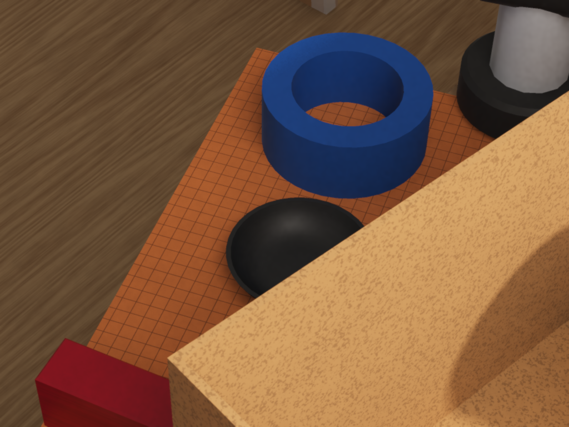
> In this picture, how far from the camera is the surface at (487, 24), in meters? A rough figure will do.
2.33 m
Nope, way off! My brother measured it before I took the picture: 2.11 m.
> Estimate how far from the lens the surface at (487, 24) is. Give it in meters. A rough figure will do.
2.11 m
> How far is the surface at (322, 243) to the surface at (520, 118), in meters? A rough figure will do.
0.15 m
